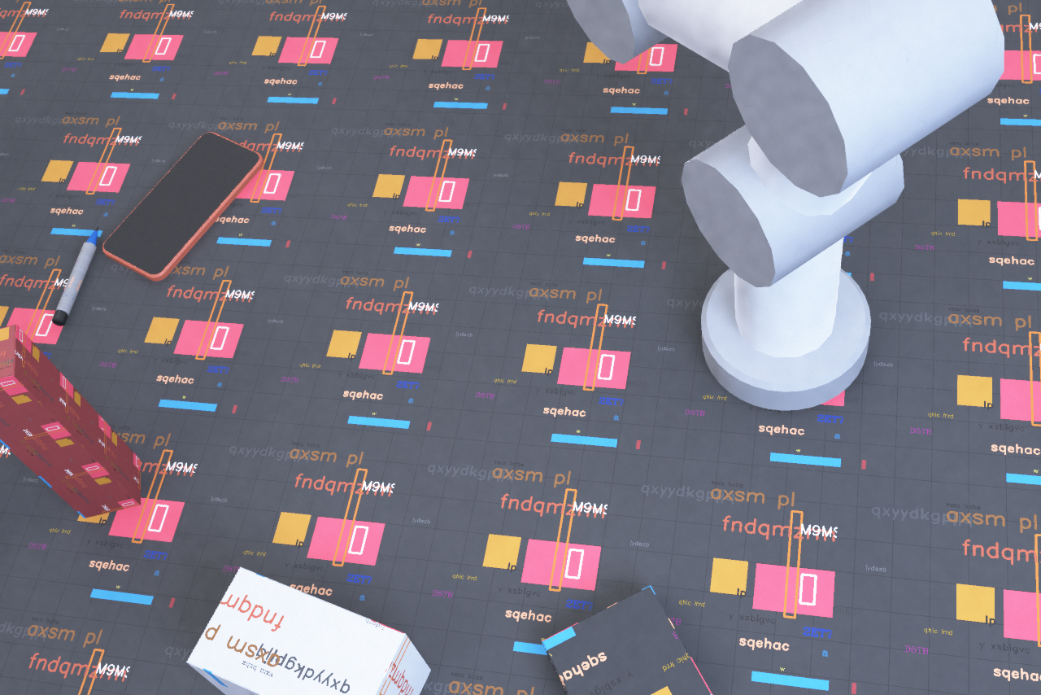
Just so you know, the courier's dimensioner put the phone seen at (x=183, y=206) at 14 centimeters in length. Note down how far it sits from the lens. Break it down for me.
Real span = 14.0 cm (given)
Endpoints: (128, 267), (236, 143)
Apparent span = √((236 − 128)² + (267 − 143)²) = 164 px
Focal length ≈ 1270 px
Depth = focal length × real span / apparent span = 1270 × 14.0 / 164 = 108.4 cm
